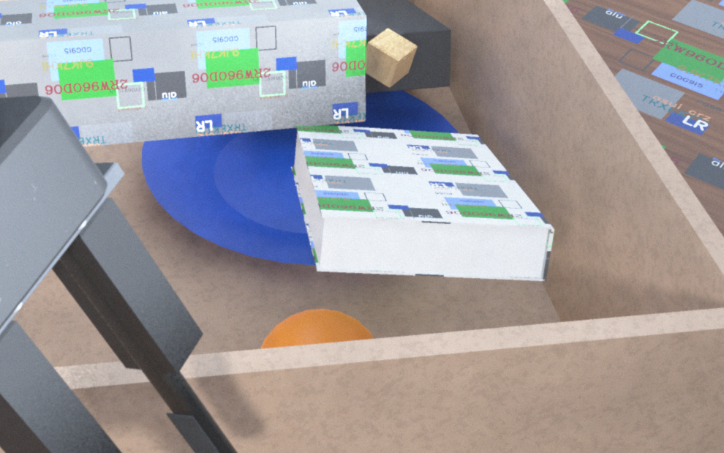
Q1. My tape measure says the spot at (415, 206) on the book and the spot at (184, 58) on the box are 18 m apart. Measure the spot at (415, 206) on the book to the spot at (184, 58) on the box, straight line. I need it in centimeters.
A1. Roughly 18.1 centimeters. The 18 m figure must have the wrong number or unit.

